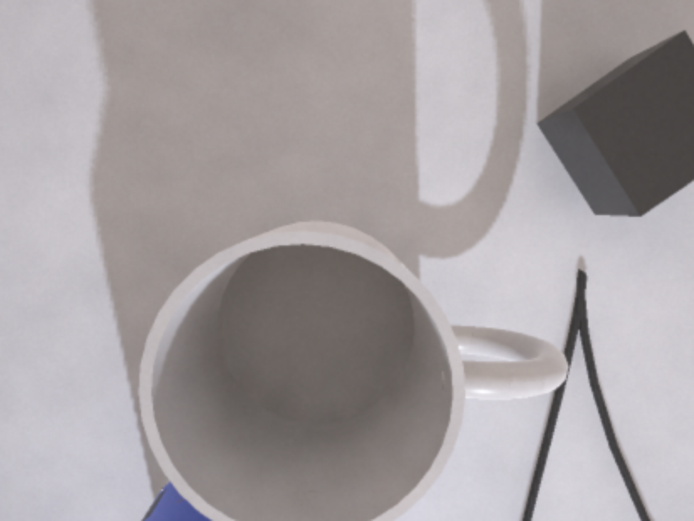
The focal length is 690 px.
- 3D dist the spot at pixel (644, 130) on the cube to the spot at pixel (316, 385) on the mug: 0.14 meters
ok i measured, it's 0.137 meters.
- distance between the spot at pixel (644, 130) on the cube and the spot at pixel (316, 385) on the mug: 0.137 meters
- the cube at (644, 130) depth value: 0.209 meters
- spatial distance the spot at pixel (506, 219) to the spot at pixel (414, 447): 0.101 meters
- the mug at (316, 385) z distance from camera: 0.25 meters
